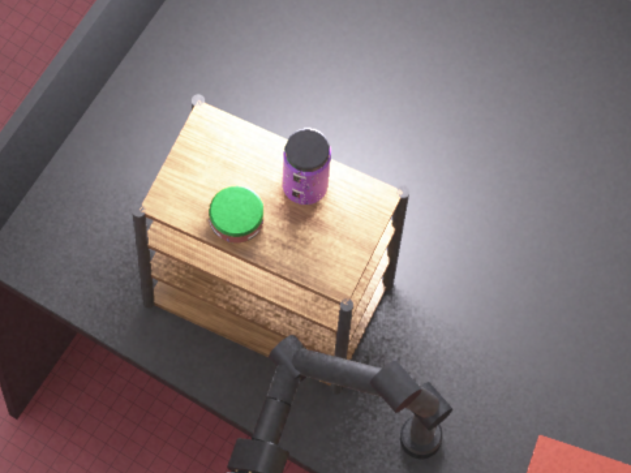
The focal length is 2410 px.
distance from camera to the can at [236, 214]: 3.68 m
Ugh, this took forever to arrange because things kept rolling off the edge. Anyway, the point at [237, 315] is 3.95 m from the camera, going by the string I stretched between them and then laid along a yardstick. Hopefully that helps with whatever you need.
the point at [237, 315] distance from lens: 3.95 m
